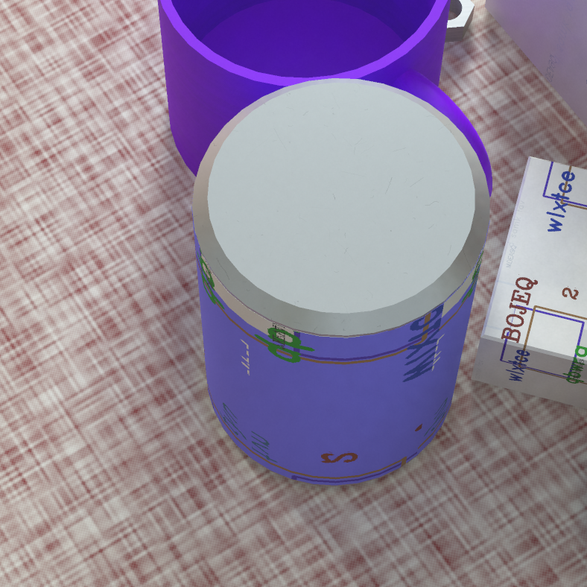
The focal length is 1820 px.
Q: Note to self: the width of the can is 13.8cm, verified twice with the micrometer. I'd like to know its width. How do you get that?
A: Physical span: about 13.8 cm, as given
So the width is 13.8 cm.
